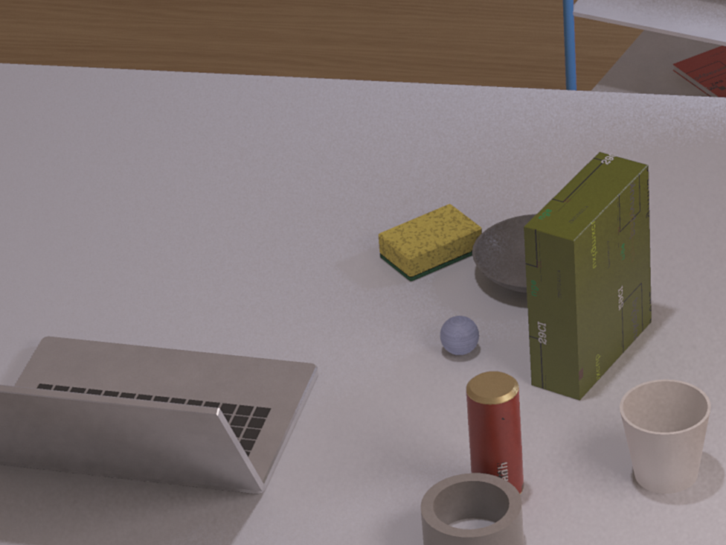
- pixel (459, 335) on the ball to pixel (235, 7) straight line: 2.53 m.
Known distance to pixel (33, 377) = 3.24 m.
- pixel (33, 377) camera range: 3.24 m.
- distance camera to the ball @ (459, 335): 3.21 m.
